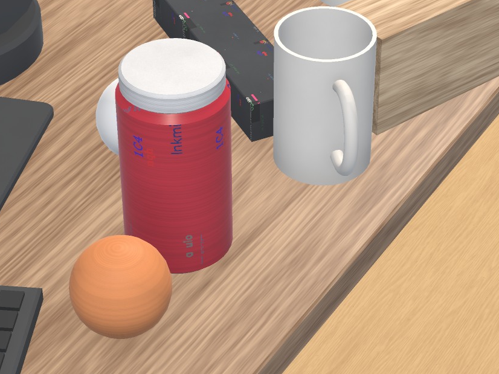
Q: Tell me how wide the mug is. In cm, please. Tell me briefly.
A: Approximately 7cm.
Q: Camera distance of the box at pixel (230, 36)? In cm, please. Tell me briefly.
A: 123cm or so.
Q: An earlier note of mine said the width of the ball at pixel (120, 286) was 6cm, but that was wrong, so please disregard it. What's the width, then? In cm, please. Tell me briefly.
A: It's about 7cm across.
